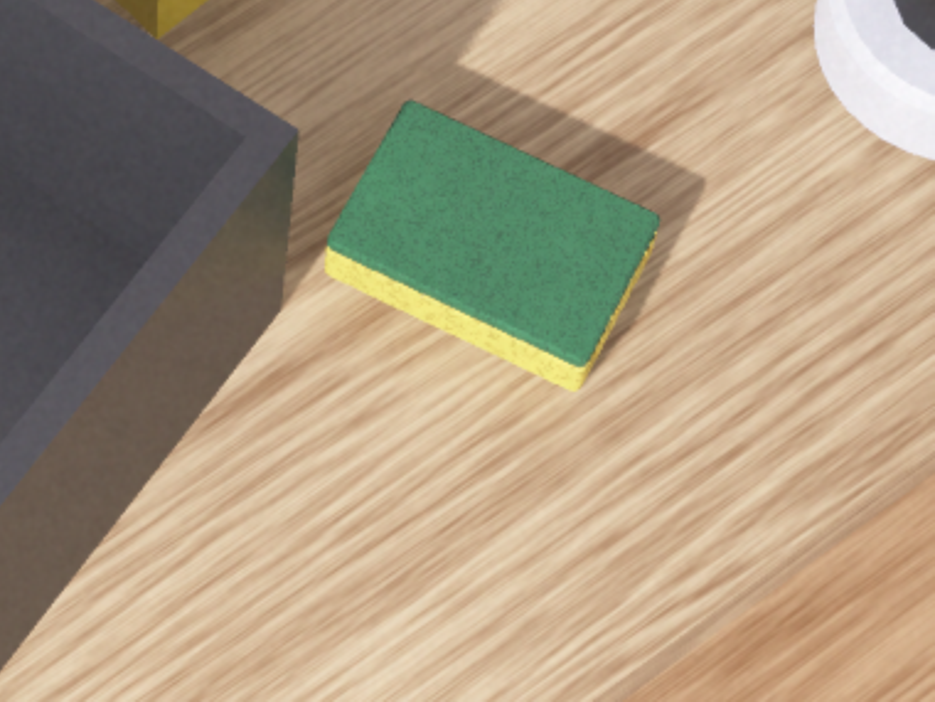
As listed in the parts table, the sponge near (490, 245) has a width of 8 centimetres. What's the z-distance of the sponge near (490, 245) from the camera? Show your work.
Physical size ≈ 8.0 cm (as stated)
Endpoints: (447, 332), (531, 156)
Size in the image = √((531 - 447)² + (332 - 156)²) = 195 px
Focal length ≈ 4020 px
Depth = focal length · physical size / size in the image = 4020 · 8.0 / 195 = 164.9 cm
